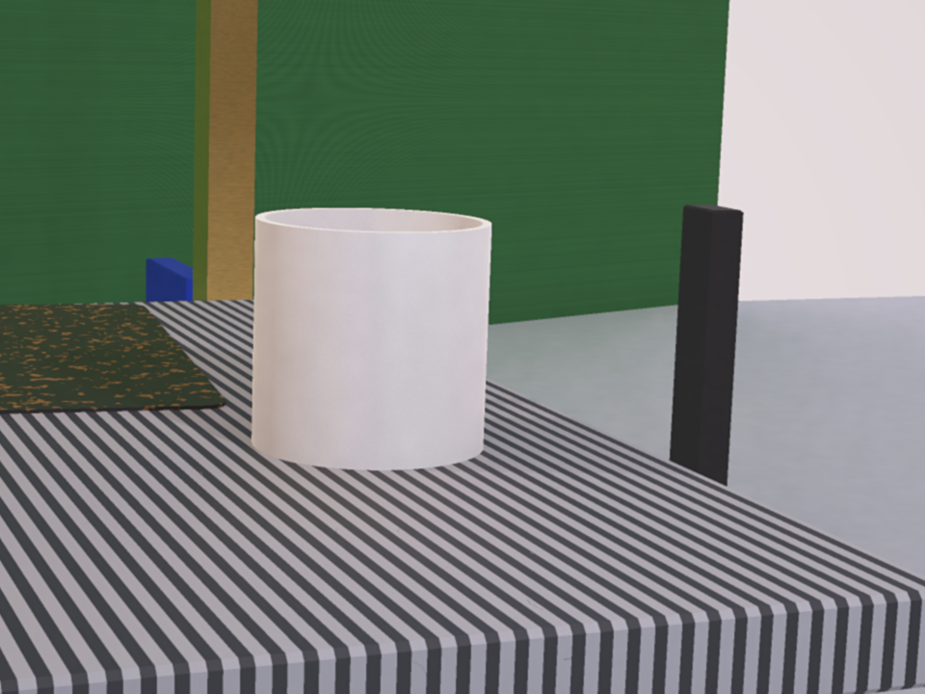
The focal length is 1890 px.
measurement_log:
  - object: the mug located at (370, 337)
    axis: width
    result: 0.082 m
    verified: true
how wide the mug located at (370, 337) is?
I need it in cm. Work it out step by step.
Actual size = 8.2 cm (your figure)
No estimate is needed, so the answer is 8.2 cm.
